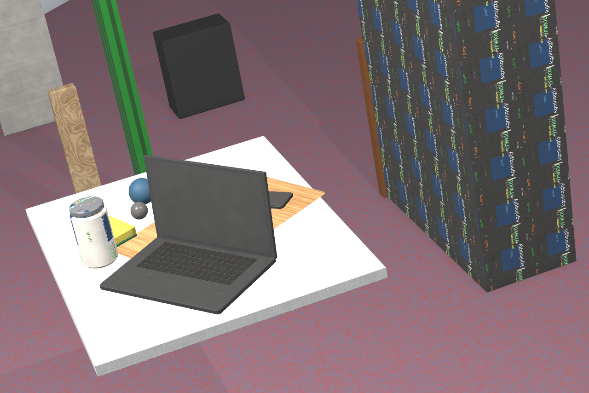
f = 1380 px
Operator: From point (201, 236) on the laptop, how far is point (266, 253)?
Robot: 18 centimeters.
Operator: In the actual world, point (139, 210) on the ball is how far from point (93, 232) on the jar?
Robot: 23 centimeters.
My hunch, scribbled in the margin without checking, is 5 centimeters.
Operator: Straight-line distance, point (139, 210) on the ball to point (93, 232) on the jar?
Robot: 23 centimeters.
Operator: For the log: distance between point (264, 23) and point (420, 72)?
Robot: 260 centimeters.
